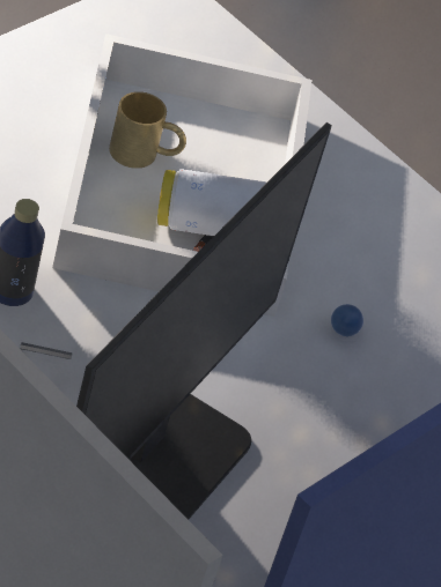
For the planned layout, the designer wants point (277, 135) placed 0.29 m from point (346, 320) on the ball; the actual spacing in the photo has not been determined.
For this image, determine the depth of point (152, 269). Along the camera's viewing axis, point (152, 269) is 2.98 m out.
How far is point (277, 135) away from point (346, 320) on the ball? Between point (346, 320) on the ball and point (277, 135), the distance is 0.38 m.
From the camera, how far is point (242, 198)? Point (242, 198) has a depth from the camera of 3.02 m.
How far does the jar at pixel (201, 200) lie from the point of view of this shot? The jar at pixel (201, 200) has a depth from the camera of 3.02 m.
